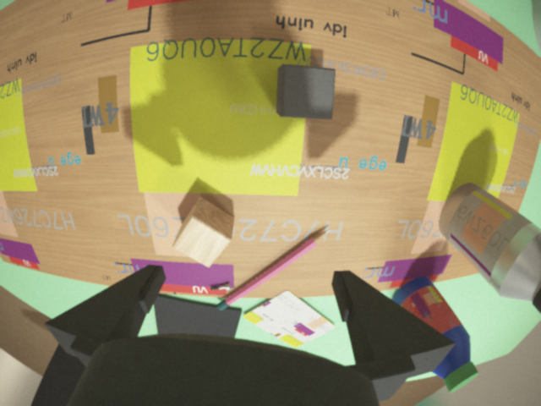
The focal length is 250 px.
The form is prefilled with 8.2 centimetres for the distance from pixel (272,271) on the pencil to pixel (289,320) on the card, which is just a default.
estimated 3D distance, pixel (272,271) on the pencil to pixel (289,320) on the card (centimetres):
7.4
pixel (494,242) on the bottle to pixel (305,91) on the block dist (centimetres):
16
